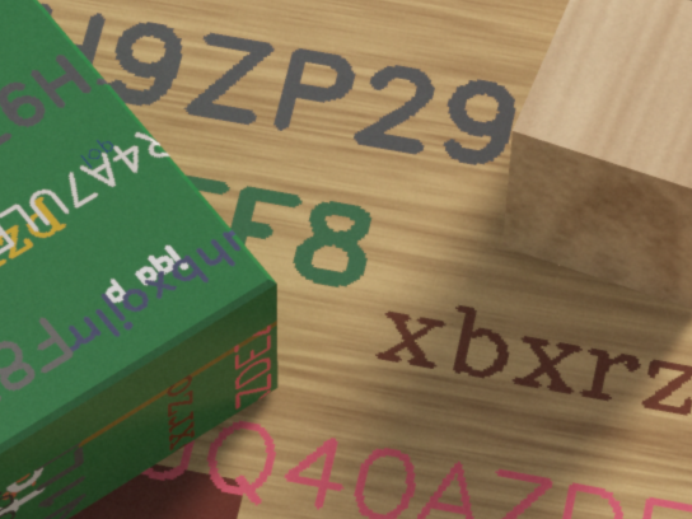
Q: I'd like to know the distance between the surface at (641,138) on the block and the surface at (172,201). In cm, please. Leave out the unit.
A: 6.2
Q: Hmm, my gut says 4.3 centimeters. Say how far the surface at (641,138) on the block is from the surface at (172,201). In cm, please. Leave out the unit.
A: 6.2
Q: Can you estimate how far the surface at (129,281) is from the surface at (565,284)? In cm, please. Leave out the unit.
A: 6.7
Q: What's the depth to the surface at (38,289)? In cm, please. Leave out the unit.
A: 50.1
